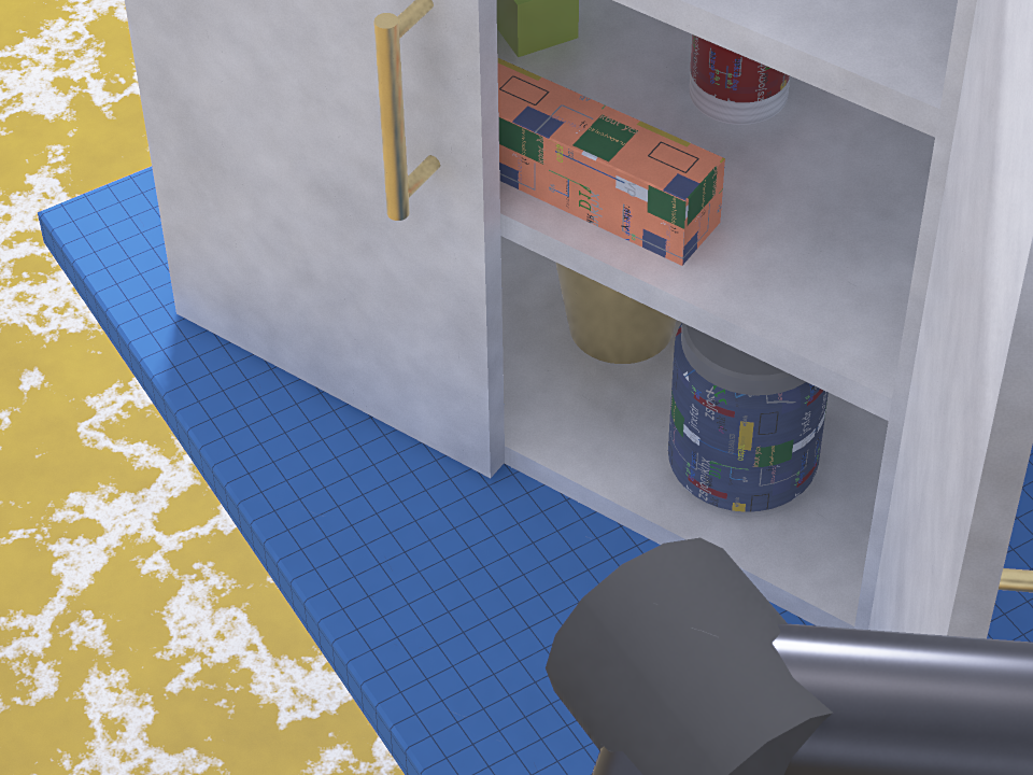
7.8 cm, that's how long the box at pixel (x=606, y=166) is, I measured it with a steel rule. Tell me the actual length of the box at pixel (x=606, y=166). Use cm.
7.8 cm
